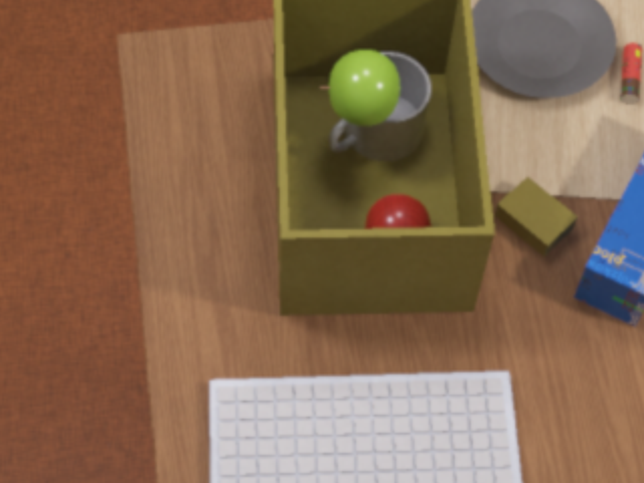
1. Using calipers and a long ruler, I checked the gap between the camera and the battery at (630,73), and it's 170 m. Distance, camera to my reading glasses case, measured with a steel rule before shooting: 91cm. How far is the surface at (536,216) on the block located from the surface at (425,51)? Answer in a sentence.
I get 22cm.
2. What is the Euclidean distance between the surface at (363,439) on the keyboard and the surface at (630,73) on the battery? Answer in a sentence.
My estimate is 53cm.
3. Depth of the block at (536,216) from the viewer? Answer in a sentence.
It's roughly 164cm from the lens.
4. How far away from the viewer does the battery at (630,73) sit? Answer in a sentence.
It looks closer to 173cm, so I'd double-check that 170 m.
